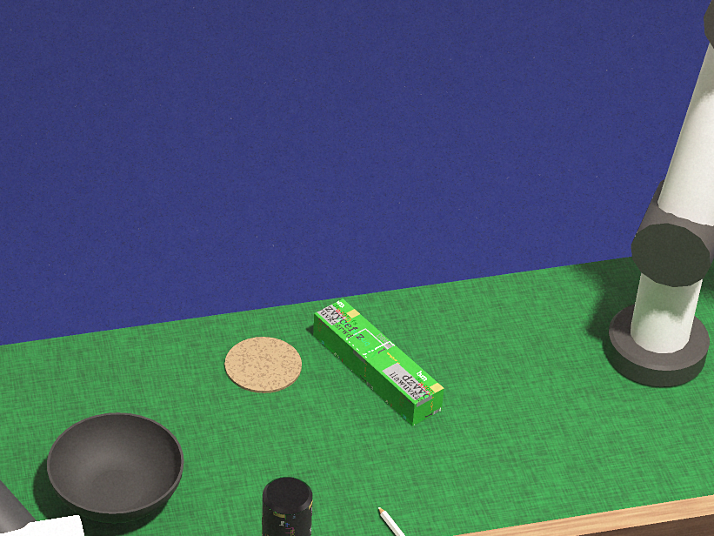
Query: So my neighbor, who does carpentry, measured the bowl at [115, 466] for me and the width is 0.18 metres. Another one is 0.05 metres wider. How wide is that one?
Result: 0.23 metres
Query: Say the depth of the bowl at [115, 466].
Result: 2.7 metres
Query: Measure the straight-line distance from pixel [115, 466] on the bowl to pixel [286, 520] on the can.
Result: 0.34 metres
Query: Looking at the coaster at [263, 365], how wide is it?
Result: 0.11 metres
